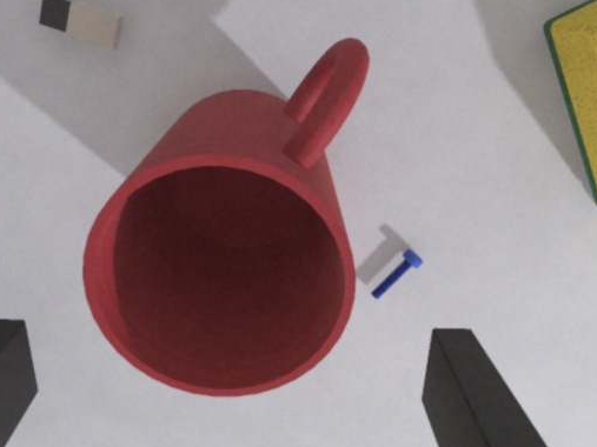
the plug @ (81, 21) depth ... 221 millimetres
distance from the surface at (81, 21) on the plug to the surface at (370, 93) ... 123 millimetres
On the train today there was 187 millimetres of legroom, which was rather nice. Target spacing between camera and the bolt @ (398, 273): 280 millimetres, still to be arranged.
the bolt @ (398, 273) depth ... 270 millimetres
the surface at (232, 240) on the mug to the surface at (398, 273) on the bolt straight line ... 81 millimetres
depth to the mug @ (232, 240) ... 264 millimetres
